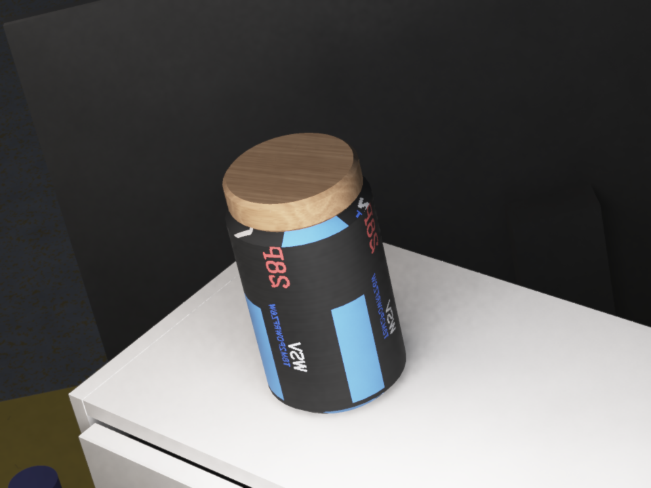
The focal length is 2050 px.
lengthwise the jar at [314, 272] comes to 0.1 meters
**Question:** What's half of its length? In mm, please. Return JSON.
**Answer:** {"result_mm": 50}

